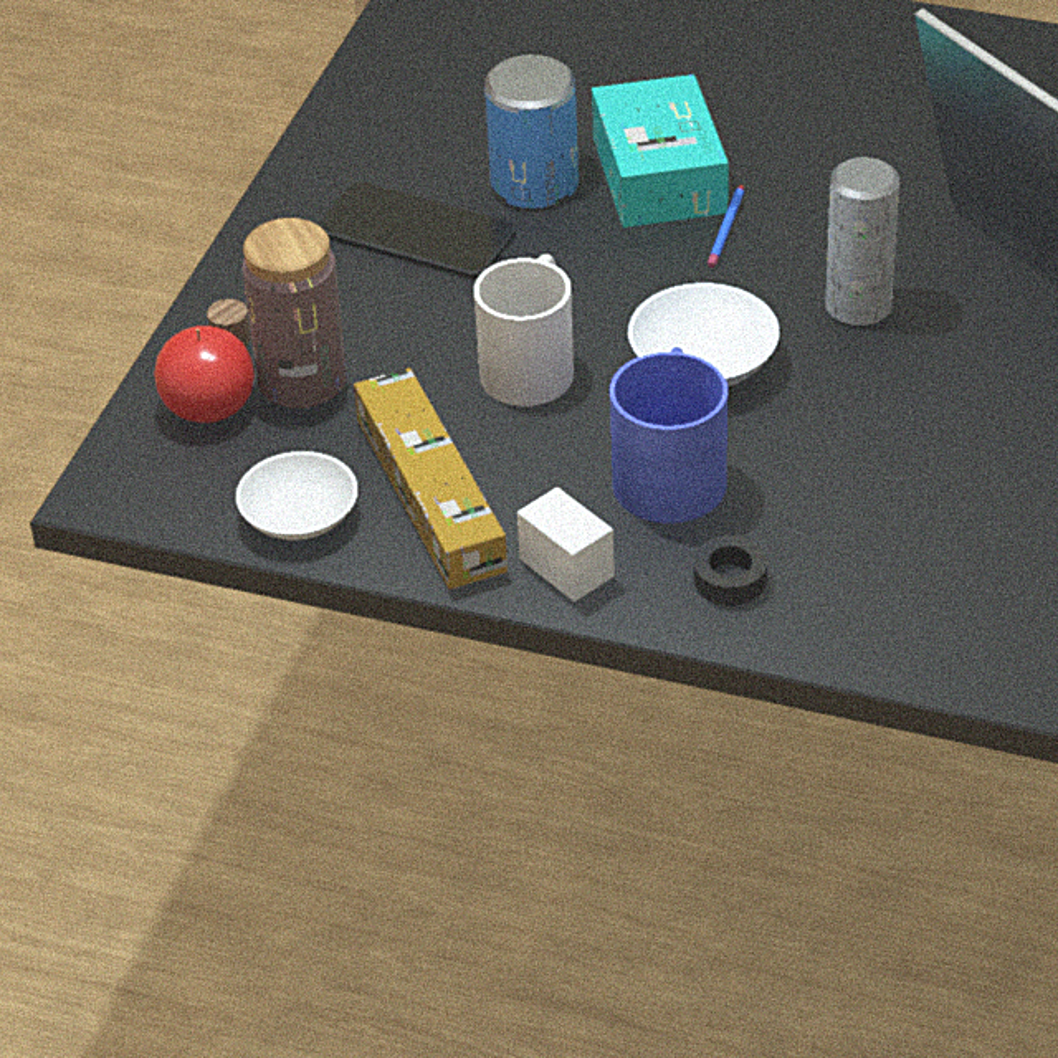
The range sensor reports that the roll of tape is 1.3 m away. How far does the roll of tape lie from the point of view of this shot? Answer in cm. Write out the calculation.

Distance from the camera: about 130.0 cm, as given
No estimate is needed, so the answer is 130.0 cm.
